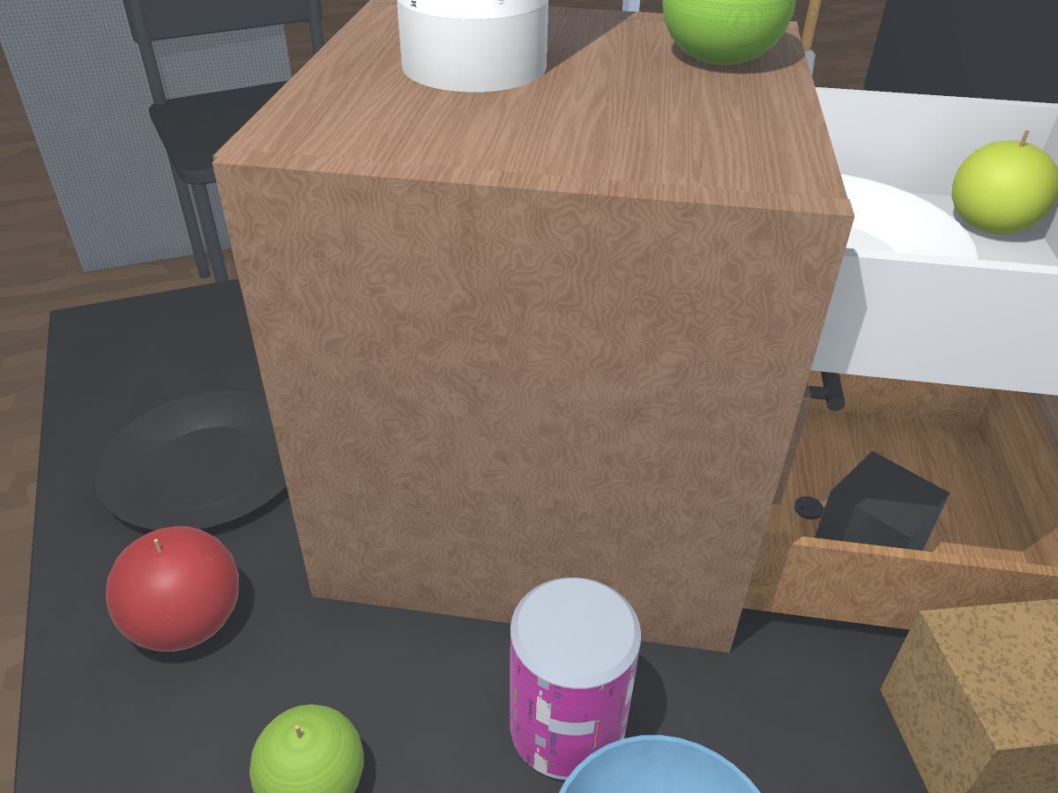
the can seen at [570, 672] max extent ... 11.5 centimetres
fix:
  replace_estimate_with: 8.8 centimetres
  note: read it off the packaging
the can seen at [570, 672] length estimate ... 8.8 centimetres
